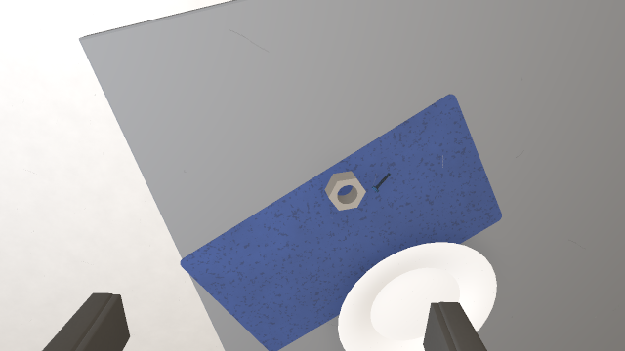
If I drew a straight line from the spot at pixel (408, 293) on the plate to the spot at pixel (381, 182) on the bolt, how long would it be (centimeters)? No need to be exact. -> 19cm
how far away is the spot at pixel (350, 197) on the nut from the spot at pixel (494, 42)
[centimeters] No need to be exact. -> 23cm
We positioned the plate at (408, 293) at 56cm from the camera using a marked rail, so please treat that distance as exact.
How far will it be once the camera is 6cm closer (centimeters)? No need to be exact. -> 50cm
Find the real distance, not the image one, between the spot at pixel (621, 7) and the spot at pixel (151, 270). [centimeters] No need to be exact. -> 145cm
